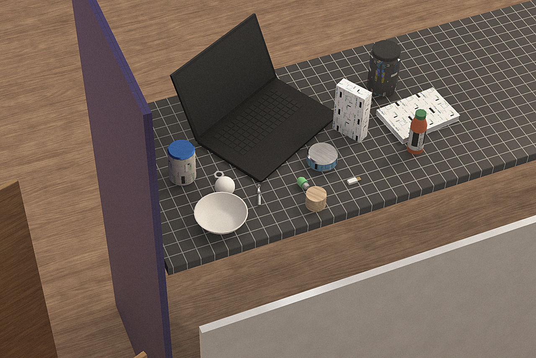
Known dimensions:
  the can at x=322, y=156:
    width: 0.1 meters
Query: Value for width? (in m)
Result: 0.1
